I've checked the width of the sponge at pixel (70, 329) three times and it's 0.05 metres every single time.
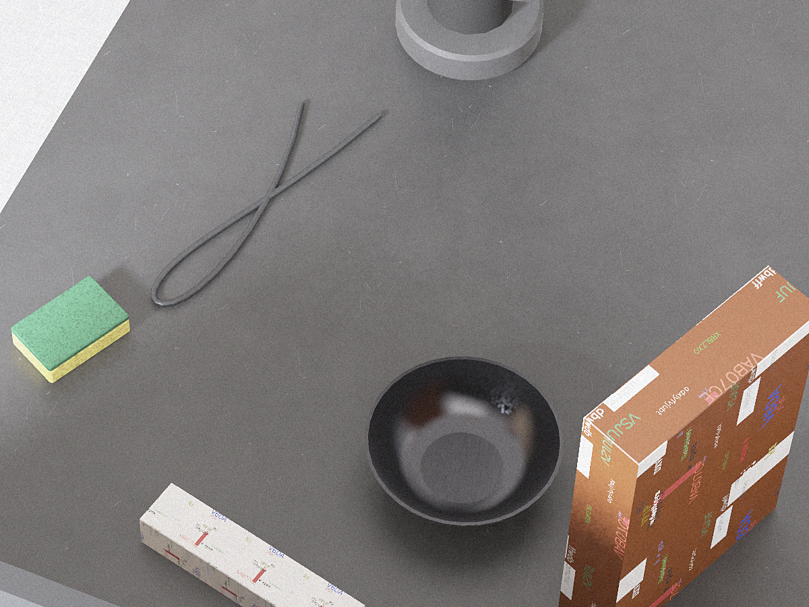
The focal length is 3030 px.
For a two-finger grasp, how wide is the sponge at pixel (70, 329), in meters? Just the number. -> 0.05
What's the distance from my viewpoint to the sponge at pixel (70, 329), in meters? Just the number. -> 2.12
